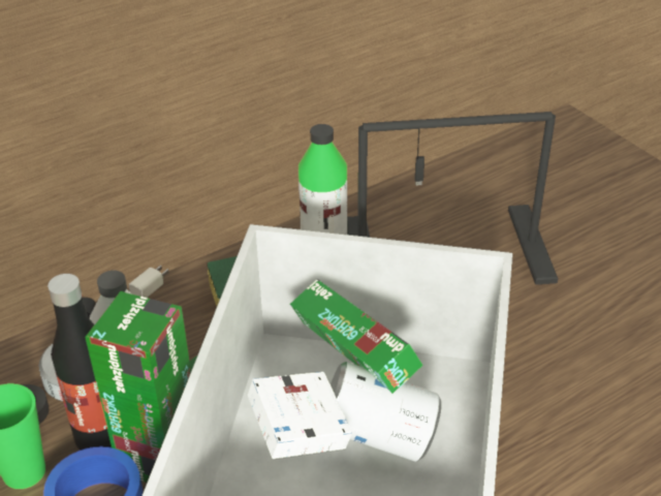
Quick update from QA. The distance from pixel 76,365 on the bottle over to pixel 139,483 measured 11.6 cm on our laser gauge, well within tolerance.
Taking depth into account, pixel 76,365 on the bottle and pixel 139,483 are 11.6 cm apart.
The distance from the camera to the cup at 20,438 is 86.7 cm.
